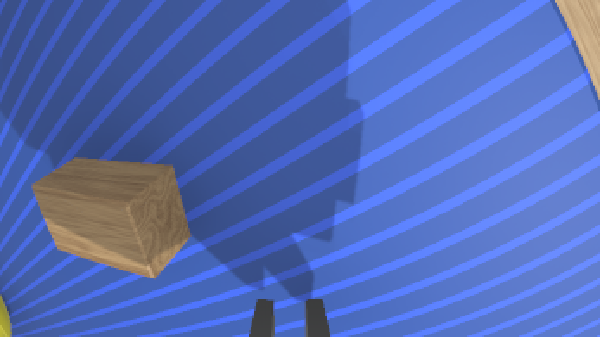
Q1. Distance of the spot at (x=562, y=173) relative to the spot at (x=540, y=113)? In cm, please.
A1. 2 centimetres

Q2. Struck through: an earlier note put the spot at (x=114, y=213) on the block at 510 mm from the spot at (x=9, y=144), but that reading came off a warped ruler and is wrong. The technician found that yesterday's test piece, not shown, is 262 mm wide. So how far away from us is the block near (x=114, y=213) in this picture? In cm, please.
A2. 10.2 centimetres

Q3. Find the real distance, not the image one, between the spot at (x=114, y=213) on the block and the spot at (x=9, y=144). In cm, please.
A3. 10.4 centimetres

